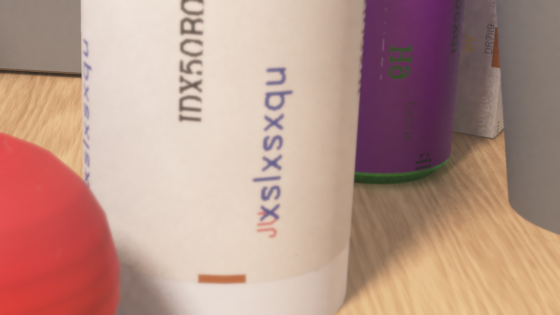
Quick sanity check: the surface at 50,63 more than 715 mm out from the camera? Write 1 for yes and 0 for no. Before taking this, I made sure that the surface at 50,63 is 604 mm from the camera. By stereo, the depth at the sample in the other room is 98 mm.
0
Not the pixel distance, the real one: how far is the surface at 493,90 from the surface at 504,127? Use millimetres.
82 mm
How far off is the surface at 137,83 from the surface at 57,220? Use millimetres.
66 mm
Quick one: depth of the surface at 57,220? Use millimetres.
268 mm
